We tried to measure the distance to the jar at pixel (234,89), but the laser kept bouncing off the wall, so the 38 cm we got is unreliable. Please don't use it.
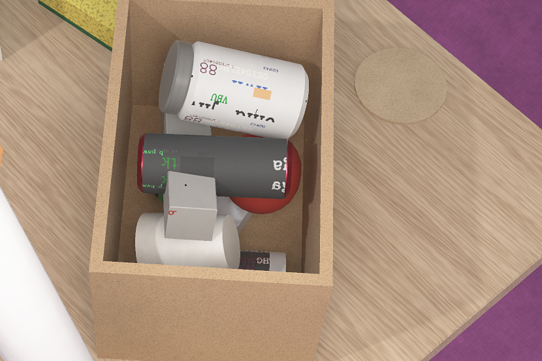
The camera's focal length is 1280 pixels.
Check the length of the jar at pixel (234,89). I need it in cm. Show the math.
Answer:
Depth ≈ 112.8 cm
Edges: (162, 74), (306, 106)
Span in pixels = √((306 − 162)² + (106 − 74)²) = 148 px
Physical span = depth × span in pixels / focal length = 112.8 × 148 / 1280 = 13.0 cm
